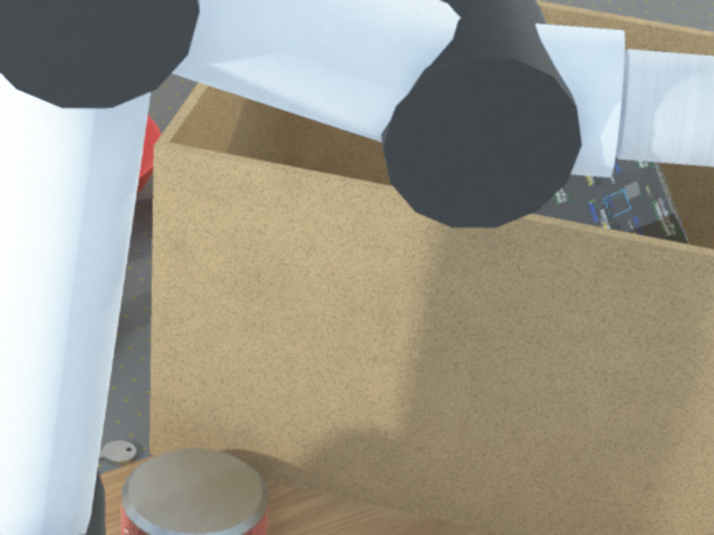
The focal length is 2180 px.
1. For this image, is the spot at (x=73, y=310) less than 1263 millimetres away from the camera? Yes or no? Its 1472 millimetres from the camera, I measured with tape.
No
